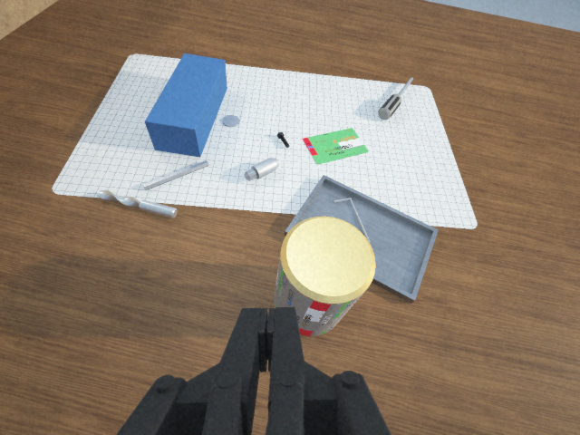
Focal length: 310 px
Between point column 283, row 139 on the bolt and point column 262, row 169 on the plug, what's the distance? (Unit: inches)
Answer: ~2.9 inches
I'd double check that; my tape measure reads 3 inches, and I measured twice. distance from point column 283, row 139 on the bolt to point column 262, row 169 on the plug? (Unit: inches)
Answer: 3 inches
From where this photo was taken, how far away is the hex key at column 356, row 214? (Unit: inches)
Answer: ~15.8 inches
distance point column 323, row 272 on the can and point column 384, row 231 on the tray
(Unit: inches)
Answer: ~7.3 inches
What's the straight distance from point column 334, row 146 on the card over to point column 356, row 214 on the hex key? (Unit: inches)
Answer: ~5 inches
